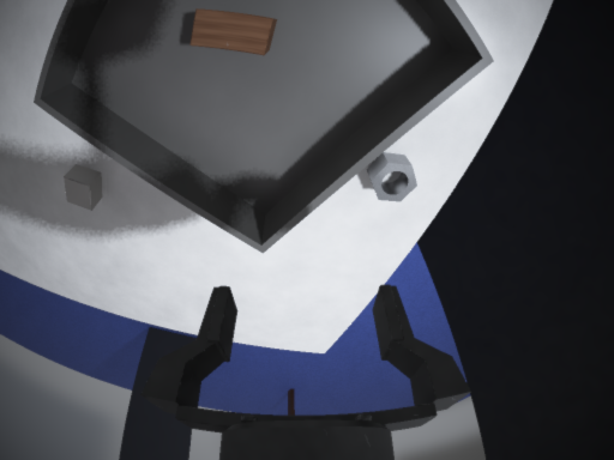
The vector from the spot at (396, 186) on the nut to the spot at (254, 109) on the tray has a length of 11.9 cm.
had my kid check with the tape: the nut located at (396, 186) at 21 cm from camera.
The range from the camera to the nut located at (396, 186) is 21 cm.
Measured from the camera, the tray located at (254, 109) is 17.2 cm away.
